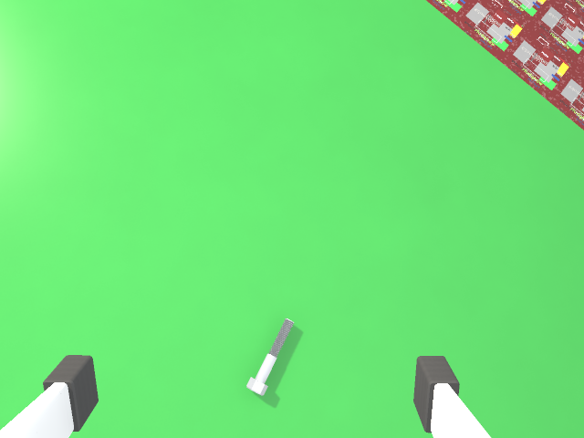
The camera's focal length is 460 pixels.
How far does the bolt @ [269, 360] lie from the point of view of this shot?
Roughly 25.4 centimetres from the viewpoint.

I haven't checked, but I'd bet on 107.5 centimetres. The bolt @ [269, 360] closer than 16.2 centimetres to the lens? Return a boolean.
False

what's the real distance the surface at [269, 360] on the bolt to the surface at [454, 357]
My estimate is 11.6 centimetres.

